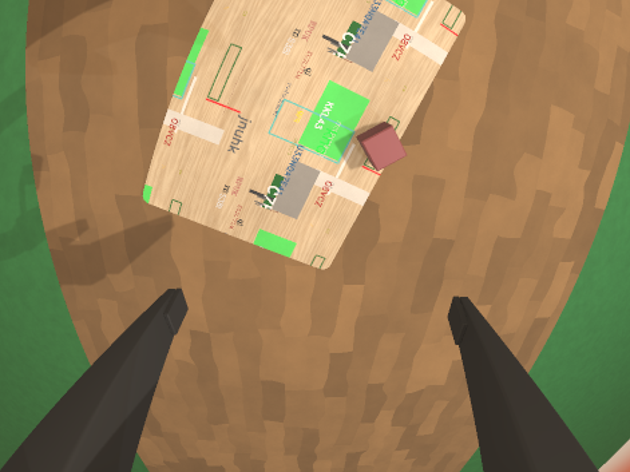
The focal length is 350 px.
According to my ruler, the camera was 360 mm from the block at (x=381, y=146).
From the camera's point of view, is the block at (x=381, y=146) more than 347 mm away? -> yes
